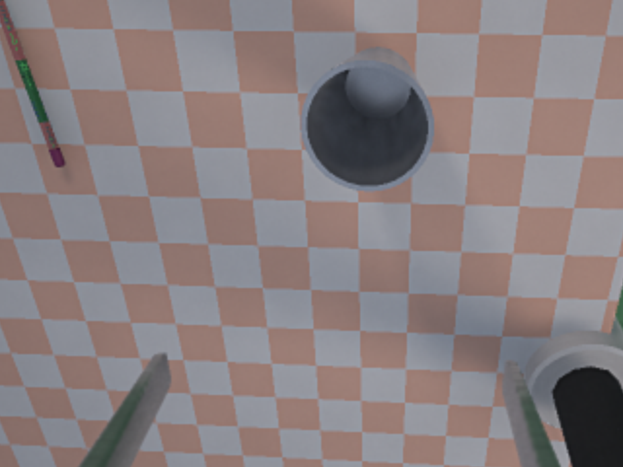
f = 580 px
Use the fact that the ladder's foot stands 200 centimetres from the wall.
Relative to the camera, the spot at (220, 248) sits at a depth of 44.2 centimetres.
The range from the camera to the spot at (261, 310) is 46.2 centimetres.
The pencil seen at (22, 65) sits 39.5 centimetres from the camera.
